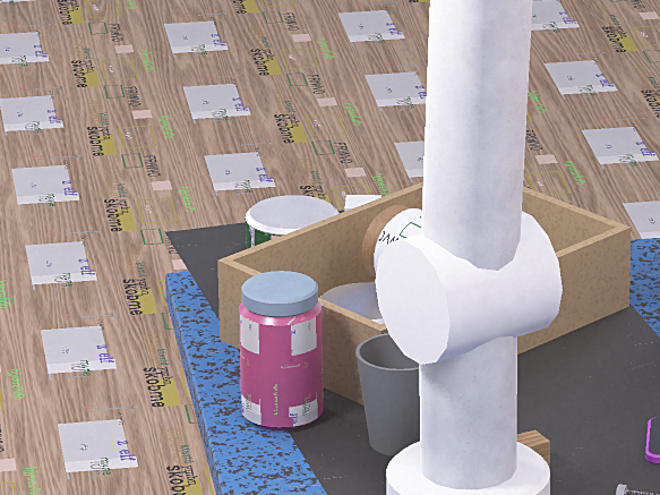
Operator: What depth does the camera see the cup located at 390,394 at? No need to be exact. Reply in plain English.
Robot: Maybe 10ft.
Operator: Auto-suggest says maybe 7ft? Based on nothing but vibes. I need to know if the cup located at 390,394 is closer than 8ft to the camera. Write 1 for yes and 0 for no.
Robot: 0
